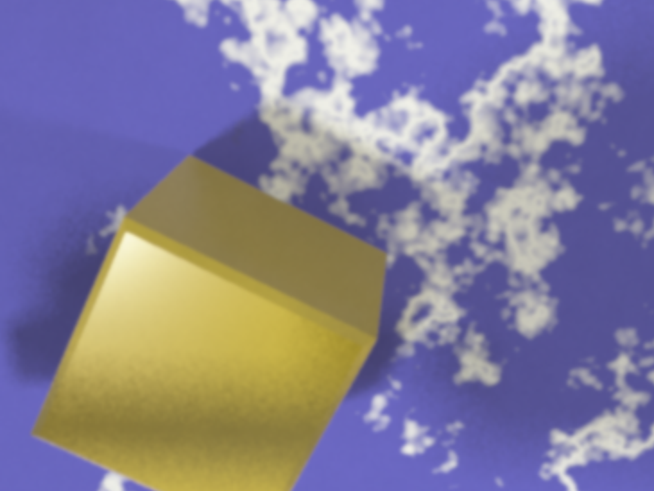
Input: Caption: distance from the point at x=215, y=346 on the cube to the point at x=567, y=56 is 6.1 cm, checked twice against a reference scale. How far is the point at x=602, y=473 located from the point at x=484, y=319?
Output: 3.3 cm
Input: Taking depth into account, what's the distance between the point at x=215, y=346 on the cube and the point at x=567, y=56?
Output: 6.1 cm
